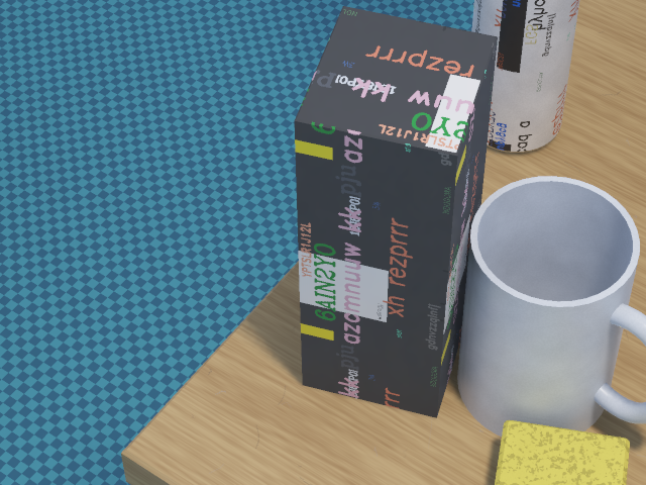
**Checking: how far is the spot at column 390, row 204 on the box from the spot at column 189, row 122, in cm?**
122.1

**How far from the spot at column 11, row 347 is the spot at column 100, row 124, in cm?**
31.2

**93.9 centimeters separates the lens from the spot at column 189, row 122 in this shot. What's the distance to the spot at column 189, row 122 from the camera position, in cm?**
93.9

